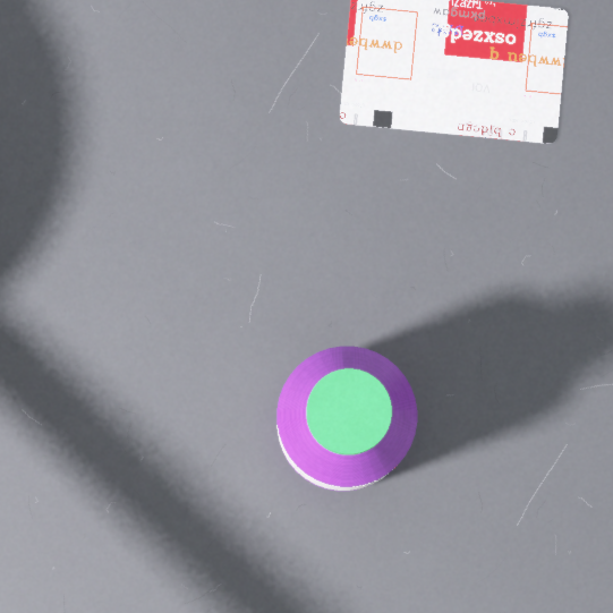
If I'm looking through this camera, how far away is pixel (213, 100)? It's about 104.3 cm away.
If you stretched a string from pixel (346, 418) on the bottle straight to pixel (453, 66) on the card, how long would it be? Around 18.3 cm.
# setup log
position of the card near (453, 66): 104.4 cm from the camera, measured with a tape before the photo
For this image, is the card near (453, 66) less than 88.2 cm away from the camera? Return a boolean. False
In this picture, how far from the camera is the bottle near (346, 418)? 92.8 cm.
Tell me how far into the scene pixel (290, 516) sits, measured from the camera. That's 102.8 cm.
